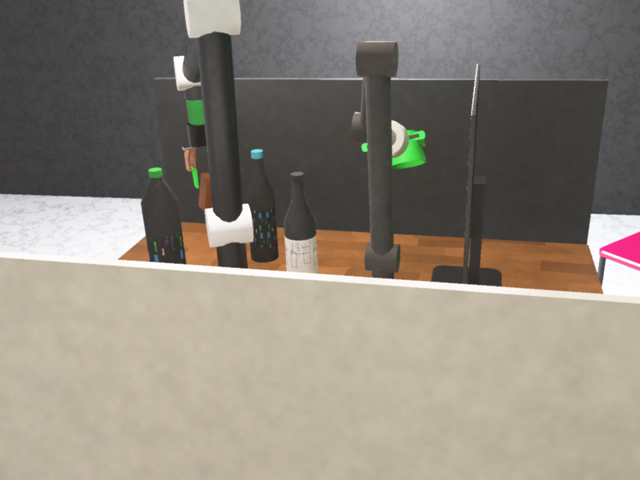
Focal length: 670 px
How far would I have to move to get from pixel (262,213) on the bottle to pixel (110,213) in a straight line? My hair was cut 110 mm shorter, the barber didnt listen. About 3425 mm.
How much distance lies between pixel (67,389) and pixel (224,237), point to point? About 487 mm.
